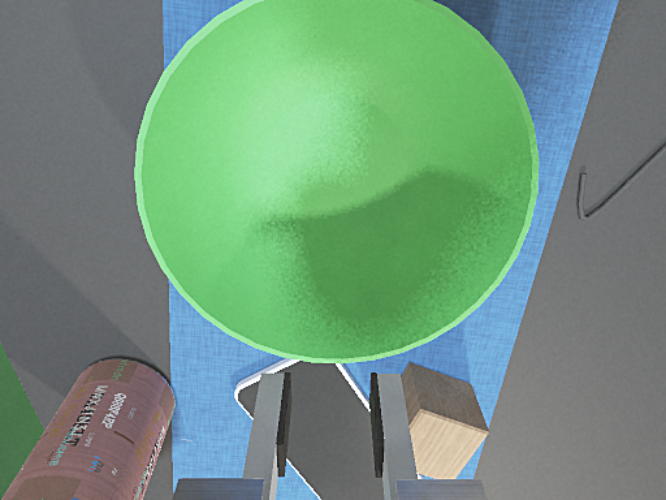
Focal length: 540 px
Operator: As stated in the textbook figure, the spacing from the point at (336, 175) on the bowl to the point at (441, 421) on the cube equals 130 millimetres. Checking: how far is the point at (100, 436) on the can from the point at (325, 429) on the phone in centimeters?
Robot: 12.1 cm.
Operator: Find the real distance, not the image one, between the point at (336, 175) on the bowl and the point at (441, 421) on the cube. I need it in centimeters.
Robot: 13 cm.
